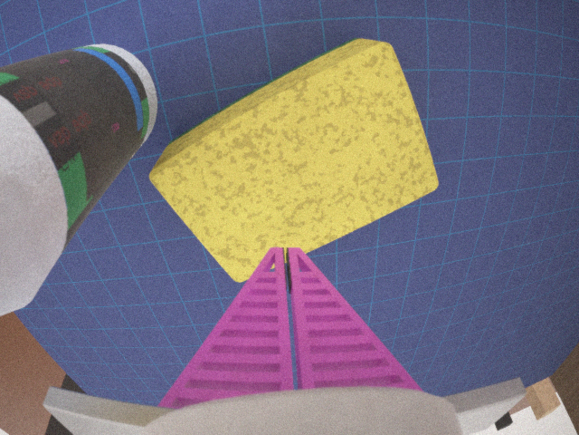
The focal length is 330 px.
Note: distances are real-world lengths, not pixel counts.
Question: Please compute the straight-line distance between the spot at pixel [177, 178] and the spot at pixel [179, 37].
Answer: Straight line: 69 mm.

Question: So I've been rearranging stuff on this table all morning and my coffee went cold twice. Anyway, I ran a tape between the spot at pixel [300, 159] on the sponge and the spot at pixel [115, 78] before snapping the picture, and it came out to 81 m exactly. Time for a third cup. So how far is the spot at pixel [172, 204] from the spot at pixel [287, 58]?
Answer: They're about 87 mm apart.

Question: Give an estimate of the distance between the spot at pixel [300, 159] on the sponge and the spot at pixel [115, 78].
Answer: Roughly 81 mm. The 81 m figure must have the wrong number or unit.

